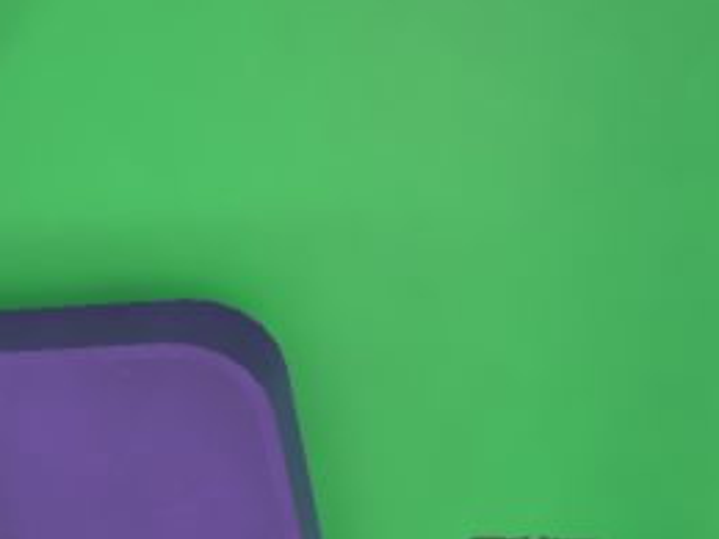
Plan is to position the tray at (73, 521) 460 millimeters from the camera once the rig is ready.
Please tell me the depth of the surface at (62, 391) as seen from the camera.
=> 506 millimeters
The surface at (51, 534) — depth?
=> 549 millimeters
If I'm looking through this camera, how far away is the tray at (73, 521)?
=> 543 millimeters
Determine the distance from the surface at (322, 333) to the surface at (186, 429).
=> 75 millimeters
